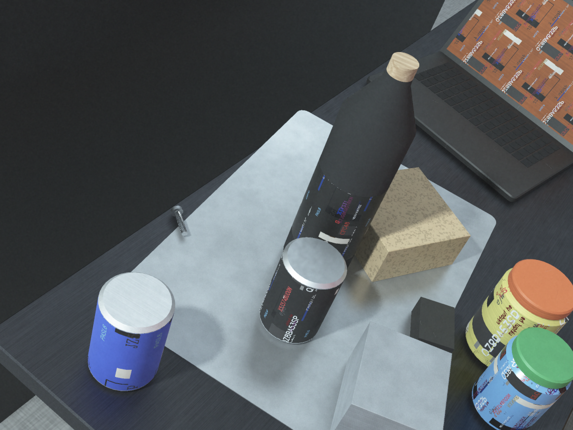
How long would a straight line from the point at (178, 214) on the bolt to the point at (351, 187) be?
0.239 meters.
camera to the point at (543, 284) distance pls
0.894 meters.
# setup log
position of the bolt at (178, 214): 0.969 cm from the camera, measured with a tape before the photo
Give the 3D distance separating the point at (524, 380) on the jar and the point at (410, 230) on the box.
0.249 meters.
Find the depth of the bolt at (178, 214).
Roughly 0.969 meters. The 0.969 cm figure must have the wrong number or unit.
